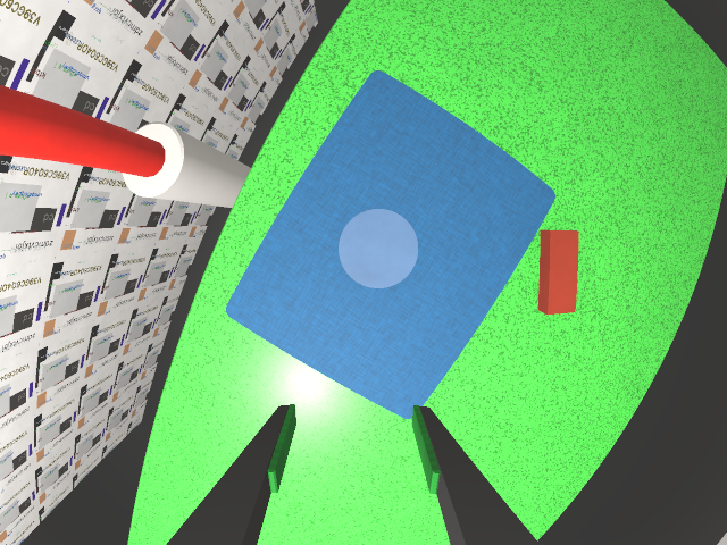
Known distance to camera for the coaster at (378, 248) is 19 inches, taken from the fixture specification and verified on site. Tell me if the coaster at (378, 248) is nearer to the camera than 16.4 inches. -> no
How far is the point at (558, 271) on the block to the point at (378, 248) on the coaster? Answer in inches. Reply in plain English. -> In the real scene, the point at (558, 271) on the block and the point at (378, 248) on the coaster are separated by 10.1 inches, point to point.
